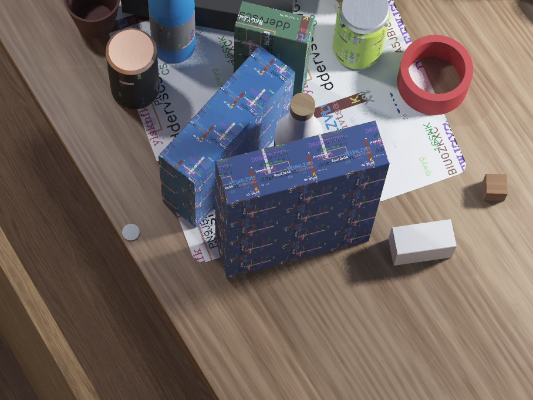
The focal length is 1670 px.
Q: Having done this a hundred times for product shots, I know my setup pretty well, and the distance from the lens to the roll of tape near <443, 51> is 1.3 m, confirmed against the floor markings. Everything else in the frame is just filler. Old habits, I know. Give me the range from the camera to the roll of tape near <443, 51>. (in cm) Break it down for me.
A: Depth = 130.0 cm, as given
There's nothing to calculate: the depth is 130.0 cm.
